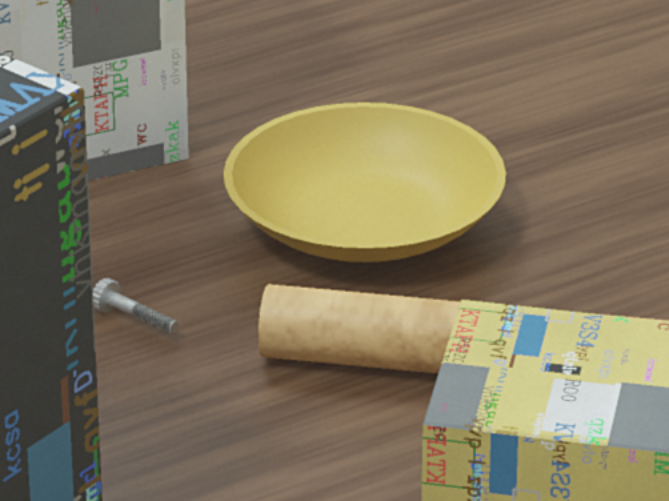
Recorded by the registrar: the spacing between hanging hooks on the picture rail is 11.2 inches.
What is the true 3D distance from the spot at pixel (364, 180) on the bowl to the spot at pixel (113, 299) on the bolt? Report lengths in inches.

Roughly 4.9 inches

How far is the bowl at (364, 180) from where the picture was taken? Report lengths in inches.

Roughly 51.2 inches

